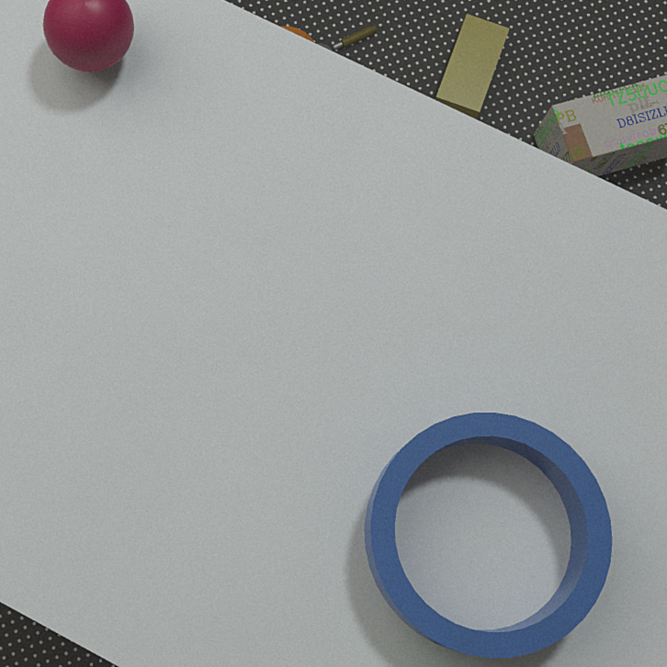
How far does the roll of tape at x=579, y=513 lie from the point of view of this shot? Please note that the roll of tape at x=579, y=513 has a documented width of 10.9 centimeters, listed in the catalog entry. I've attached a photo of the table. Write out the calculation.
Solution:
True size ≈ 10.9 cm (your figure)
Edge pixels: (365, 535), (611, 535)
Apparent size = 611 − 365 = 246 px
Focal length ≈ 1150 px
Depth = focal length × true size ÷ apparent size = 1150 × 10.9 ÷ 246 = 51.0 cm
